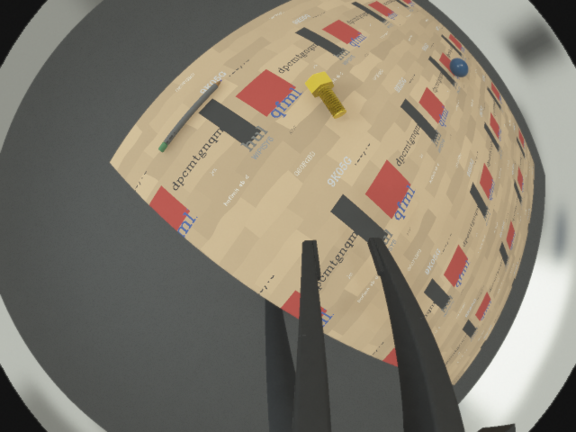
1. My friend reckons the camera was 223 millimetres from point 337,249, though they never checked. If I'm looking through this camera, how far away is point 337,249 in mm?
About 190 millimetres
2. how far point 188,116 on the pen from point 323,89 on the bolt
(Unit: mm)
About 138 millimetres
